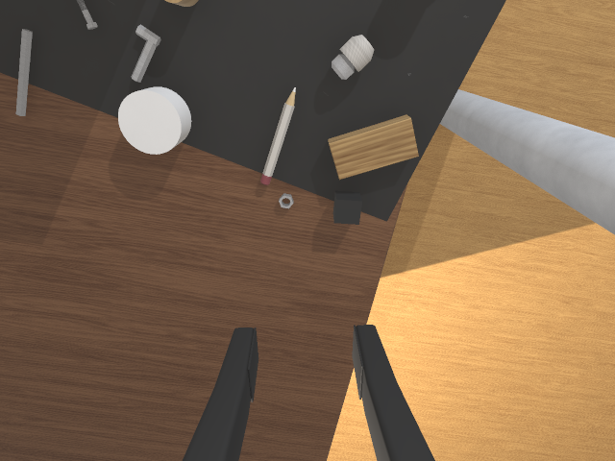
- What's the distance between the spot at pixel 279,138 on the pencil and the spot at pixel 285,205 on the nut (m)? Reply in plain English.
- Going straight from the spot at pixel 279,138 on the pencil to the spot at pixel 285,205 on the nut covers 0.068 m.
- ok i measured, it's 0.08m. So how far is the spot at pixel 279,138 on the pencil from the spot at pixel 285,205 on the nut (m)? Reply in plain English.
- The vector from the spot at pixel 279,138 on the pencil to the spot at pixel 285,205 on the nut has a length of 0.08 m.
